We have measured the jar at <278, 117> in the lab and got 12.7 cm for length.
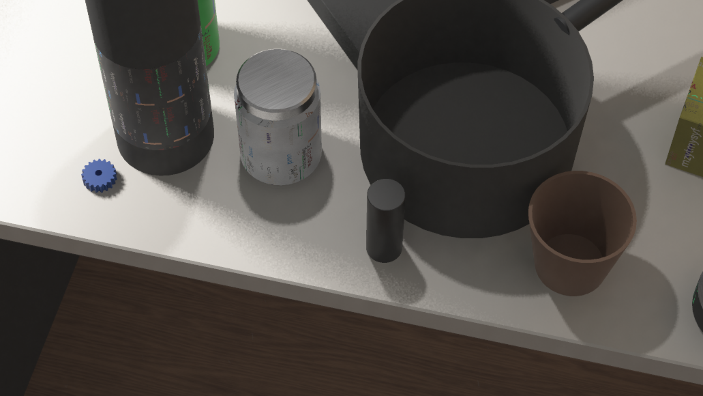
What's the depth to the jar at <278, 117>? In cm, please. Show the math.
Real size = 12.7 cm (as stated)
Opposite edges: (275, 48), (280, 184)
Apparent size = √((280 − 275)² + (184 − 48)²) = 136 px
Focal length ≈ 1470 px
Distance = focal length × real size ÷ apparent size = 1470 × 12.7 ÷ 136 = 137.3 cm
